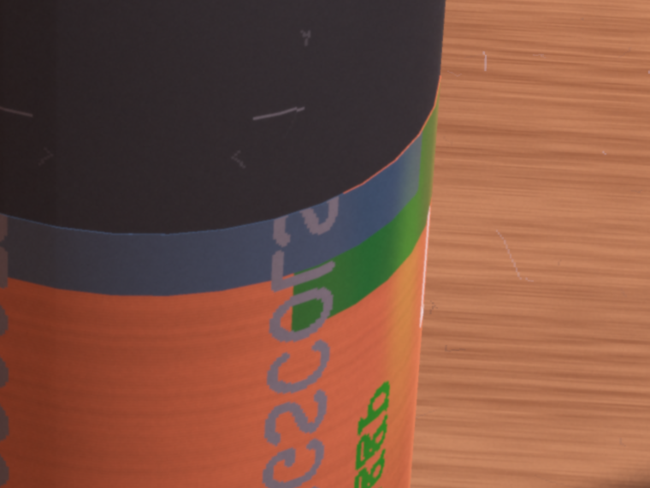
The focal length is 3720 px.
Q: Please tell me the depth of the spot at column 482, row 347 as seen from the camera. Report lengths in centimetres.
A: 67.3 cm
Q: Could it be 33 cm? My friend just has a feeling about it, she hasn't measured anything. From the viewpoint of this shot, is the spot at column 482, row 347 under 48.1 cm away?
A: nope
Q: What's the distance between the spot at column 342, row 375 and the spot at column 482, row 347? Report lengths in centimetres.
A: 20.7 cm
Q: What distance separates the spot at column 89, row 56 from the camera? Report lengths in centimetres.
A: 42.7 cm
